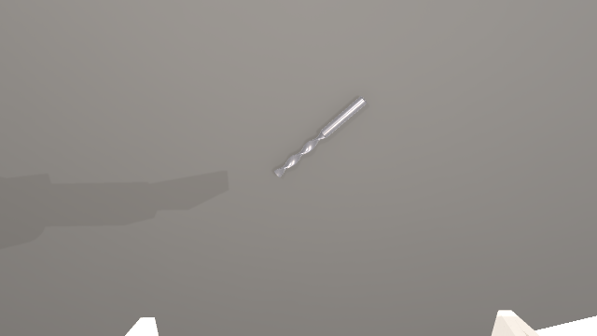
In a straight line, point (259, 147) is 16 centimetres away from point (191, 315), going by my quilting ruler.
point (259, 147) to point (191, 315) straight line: 16 centimetres.
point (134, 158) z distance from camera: 25.3 centimetres.
